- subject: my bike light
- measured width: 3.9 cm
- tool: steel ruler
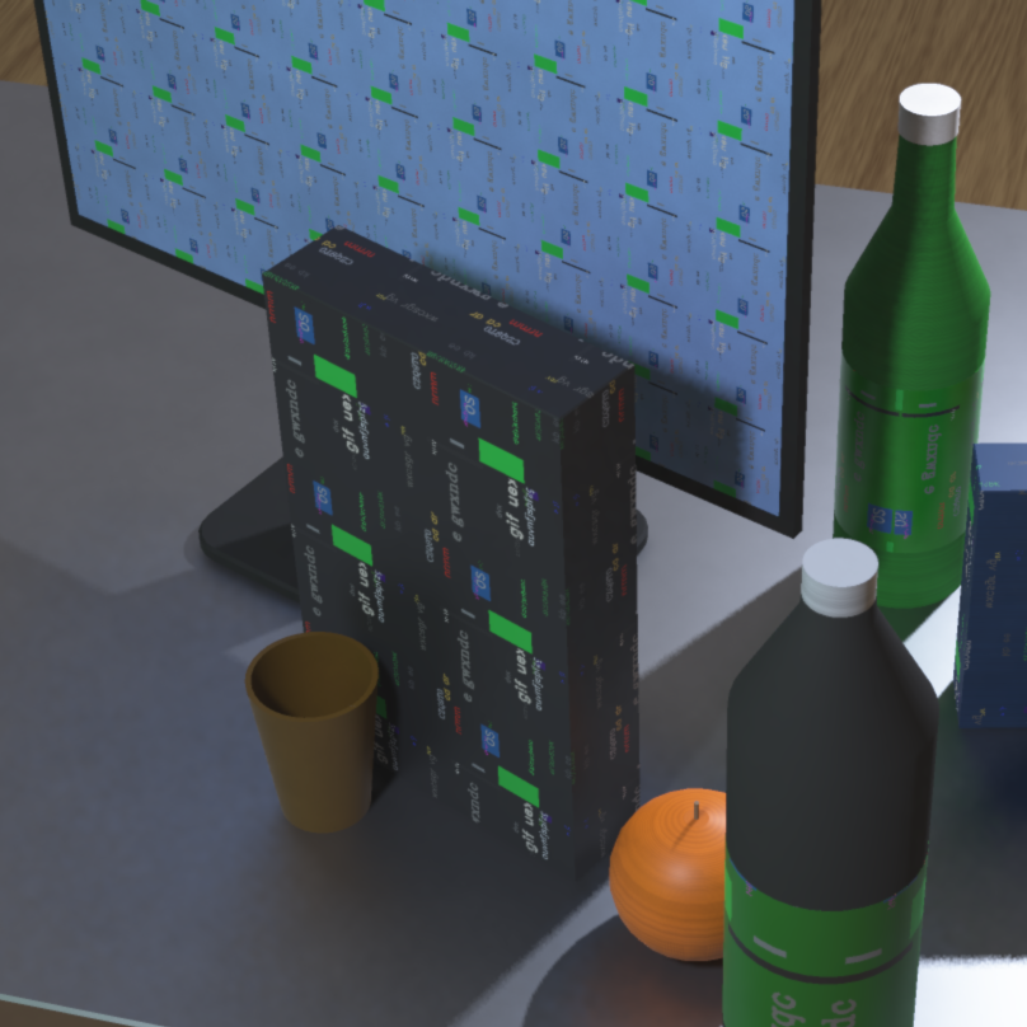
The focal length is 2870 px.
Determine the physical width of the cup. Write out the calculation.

Depth ≈ 143.1 cm
Endpoints: (259, 732), (374, 732)
Apparent size = 374 - 259 = 115 px
Actual size = depth · apparent size / focal length = 143.1 · 115 / 2870 = 5.7 cm
